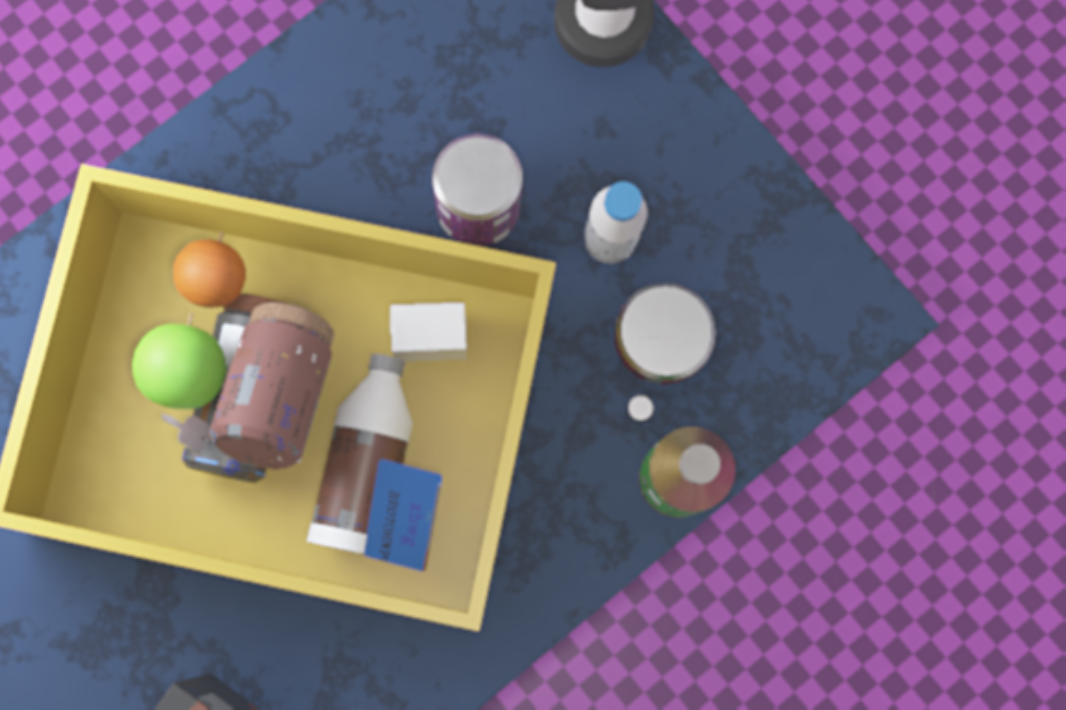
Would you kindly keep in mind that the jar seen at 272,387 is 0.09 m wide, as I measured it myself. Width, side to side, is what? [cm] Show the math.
True span = 9.0 cm, as given
There's nothing to calculate: the width is 9.0 cm.
